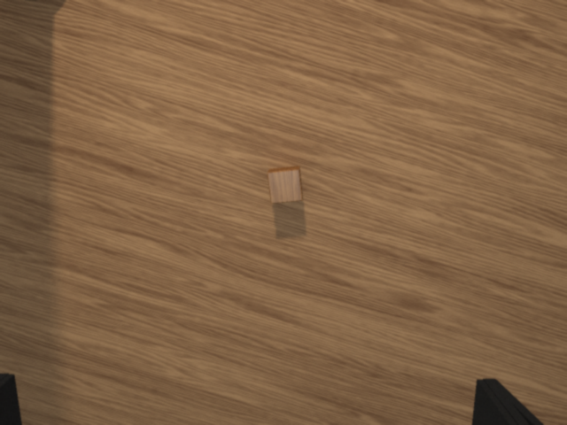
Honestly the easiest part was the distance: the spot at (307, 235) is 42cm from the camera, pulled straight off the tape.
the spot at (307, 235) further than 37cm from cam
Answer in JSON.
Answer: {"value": true}
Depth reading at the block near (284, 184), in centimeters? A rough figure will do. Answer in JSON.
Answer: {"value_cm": 38}
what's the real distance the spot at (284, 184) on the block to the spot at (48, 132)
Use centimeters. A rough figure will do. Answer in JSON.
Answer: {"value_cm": 25}
